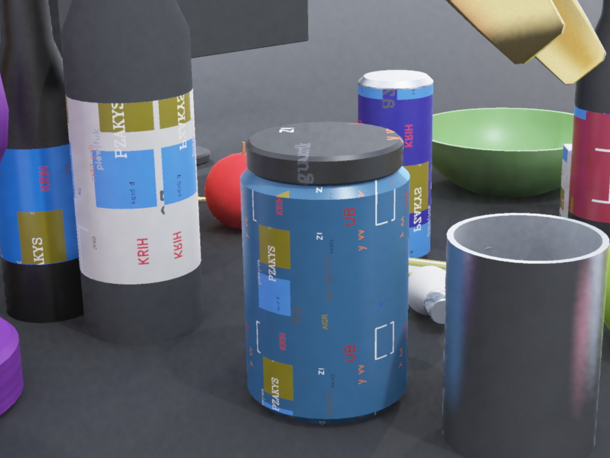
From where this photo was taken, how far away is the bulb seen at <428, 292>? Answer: 27 inches.
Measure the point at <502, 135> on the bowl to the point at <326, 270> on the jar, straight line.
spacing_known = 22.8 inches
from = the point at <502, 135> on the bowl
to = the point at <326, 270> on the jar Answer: 22.8 inches.
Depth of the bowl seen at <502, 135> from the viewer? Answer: 43.3 inches.
